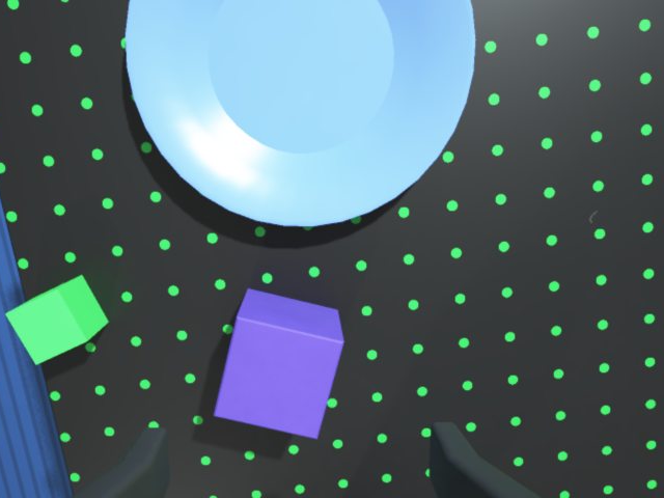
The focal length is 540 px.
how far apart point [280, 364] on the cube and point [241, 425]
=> roughly 9.2 centimetres
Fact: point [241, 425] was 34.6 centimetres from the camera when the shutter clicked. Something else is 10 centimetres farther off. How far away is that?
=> 44.6 centimetres
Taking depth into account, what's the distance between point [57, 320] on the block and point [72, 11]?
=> roughly 17.2 centimetres
